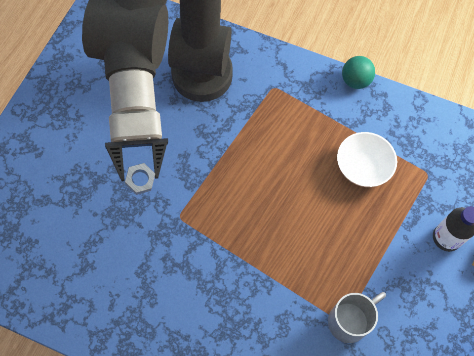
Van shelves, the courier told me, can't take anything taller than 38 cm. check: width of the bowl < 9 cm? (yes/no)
no
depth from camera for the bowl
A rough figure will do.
121 cm
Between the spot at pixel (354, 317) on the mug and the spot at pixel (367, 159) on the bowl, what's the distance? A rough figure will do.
31 cm
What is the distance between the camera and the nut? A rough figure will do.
88 cm
